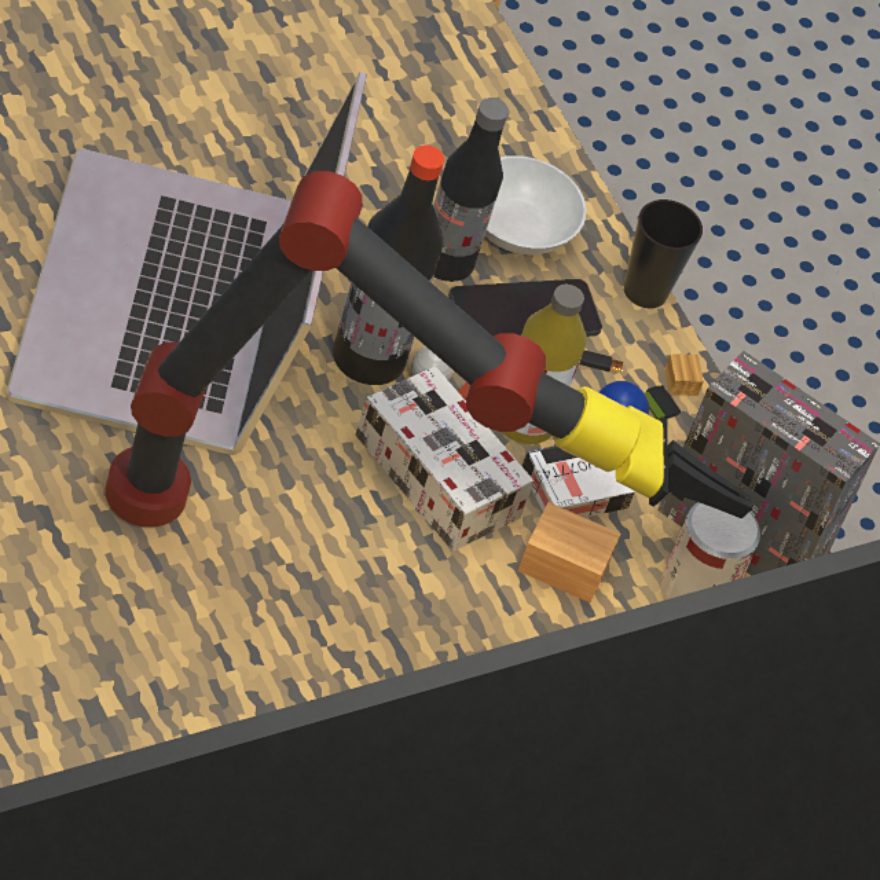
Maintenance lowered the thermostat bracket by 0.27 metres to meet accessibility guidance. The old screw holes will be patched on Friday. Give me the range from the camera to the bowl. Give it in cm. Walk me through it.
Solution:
Real span ≈ 9.8 cm
Opposite edges: (496, 200), (584, 217)
Span in pixels = √((584 − 496)² + (217 − 200)²) = 90 px
Focal length ≈ 3830 px
Depth = focal length × real span ÷ span in pixels = 3830 × 9.8 ÷ 90 = 417.0 cm
